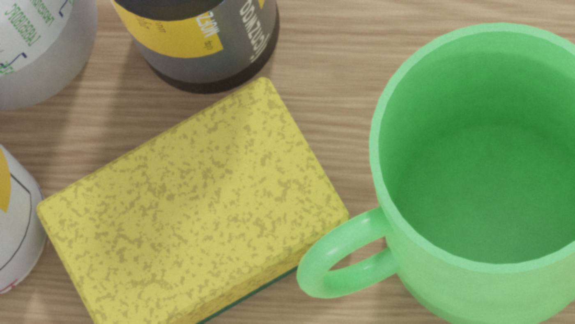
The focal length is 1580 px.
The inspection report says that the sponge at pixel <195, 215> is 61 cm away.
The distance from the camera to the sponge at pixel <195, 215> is 61 cm.
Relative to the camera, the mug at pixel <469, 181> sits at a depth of 63 cm.
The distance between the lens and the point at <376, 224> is 53.4 cm.
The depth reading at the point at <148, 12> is 56.9 cm.
